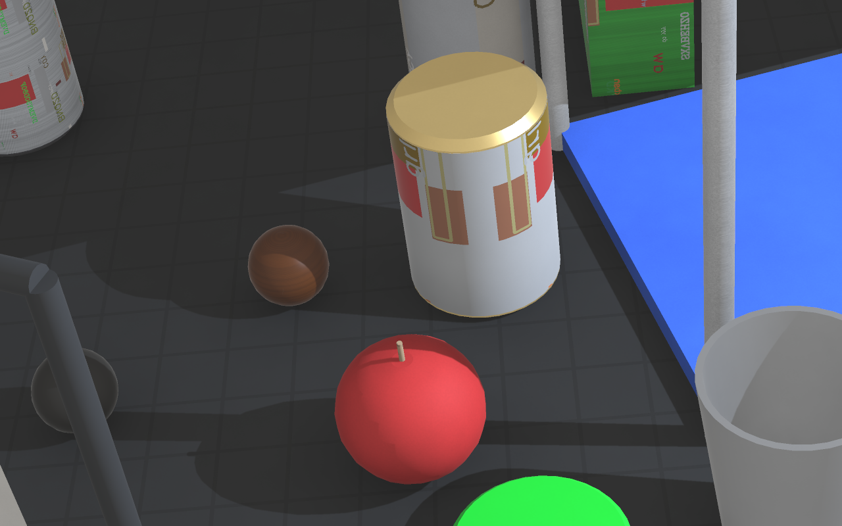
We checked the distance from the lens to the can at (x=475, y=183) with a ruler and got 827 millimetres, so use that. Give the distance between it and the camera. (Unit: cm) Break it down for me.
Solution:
Distance from the camera = 82.7 cm (given)
No estimate is needed, so the answer is 82.7 cm.
